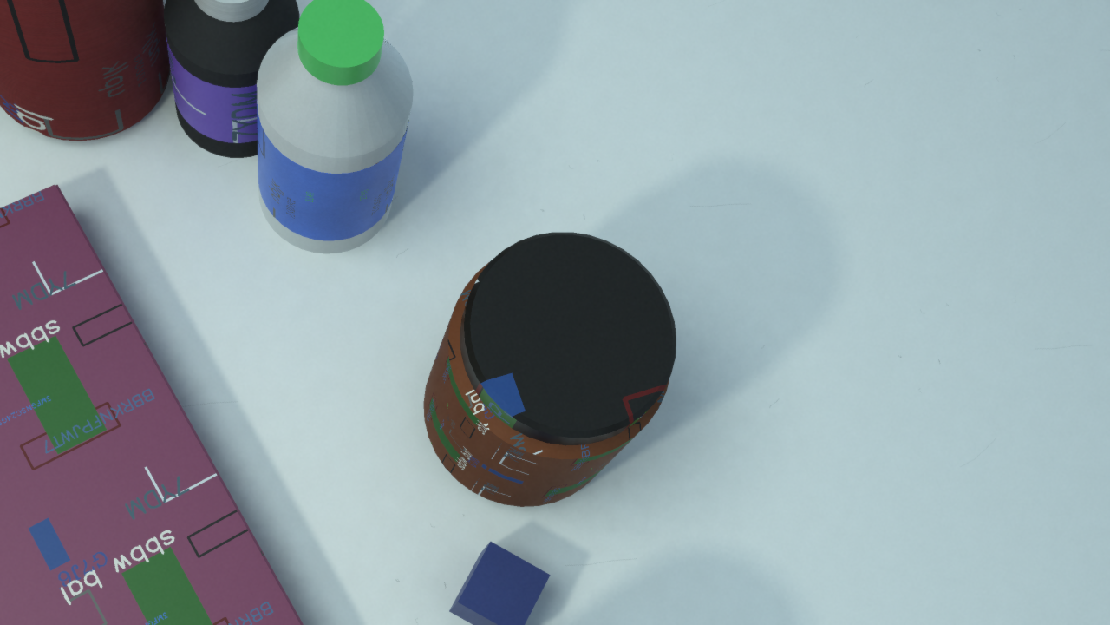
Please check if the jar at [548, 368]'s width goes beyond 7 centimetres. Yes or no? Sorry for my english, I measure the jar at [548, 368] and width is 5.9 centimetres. No
